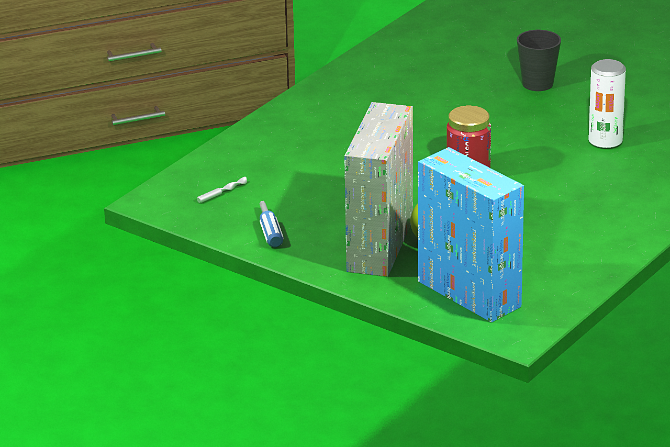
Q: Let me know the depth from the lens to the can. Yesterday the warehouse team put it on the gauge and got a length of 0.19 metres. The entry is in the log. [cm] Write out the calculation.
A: True size ~ 19.0 cm, as given
Opposite edges: (605, 148), (608, 59)
Size in the image = sqrt((608 - 605)**2 + (148 - 59)**2) = 89 px
Focal length ~ 2670 px
Distance = focal length * true size / size in the image = 2670 * 19.0 / 89 = 570.0 cm
